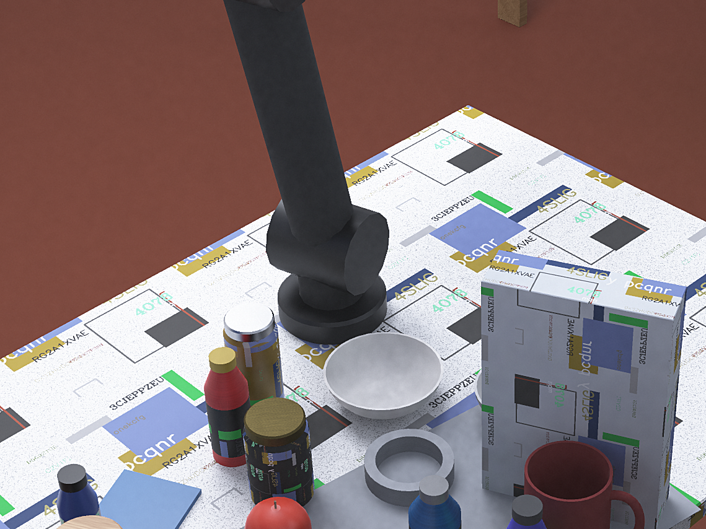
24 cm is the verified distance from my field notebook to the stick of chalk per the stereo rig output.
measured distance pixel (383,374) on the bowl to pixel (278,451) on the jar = 27 cm.
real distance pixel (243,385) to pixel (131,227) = 216 cm.
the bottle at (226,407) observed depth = 182 cm.
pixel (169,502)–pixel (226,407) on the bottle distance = 12 cm.
